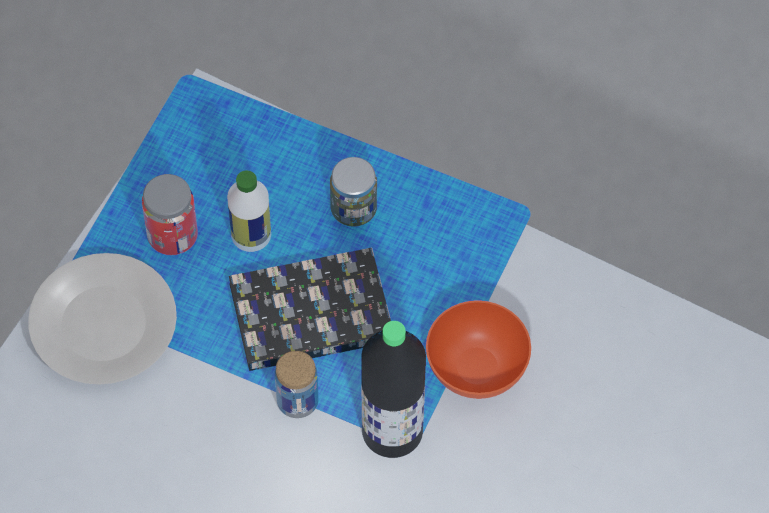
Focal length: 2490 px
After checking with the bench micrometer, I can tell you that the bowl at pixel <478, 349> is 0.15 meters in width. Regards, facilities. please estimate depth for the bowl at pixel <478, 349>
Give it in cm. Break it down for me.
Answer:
Actual span = 15.0 cm (from the question)
Opposite edges: (442, 313), (514, 384)
Span in the image = sqrt((514 - 442)^2 + (384 - 313)^2) = 101 px
Distance from the camera = focal length * actual span / span in the image = 2490 * 15.0 / 101 = 369.8 cm
